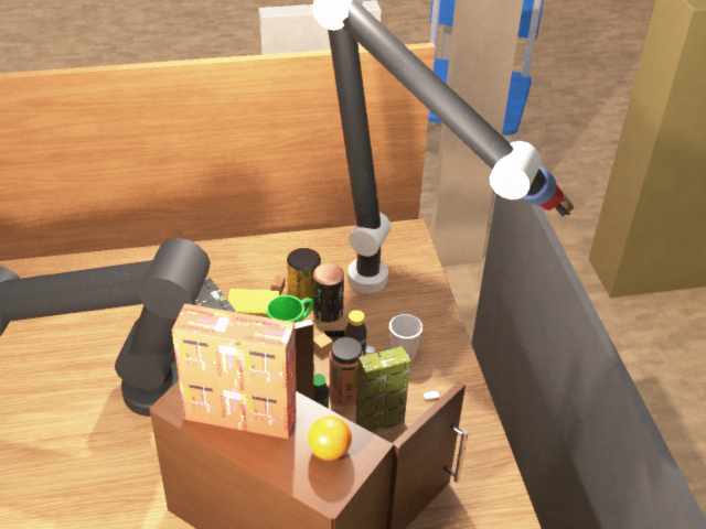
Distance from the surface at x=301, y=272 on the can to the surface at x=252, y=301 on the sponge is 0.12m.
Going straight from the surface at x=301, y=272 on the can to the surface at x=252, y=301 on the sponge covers 0.12m.
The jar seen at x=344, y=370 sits 1.69m from the camera.
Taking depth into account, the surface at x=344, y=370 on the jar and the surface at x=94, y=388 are 0.47m apart.
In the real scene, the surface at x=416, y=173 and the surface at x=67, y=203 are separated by 0.76m, point to point.
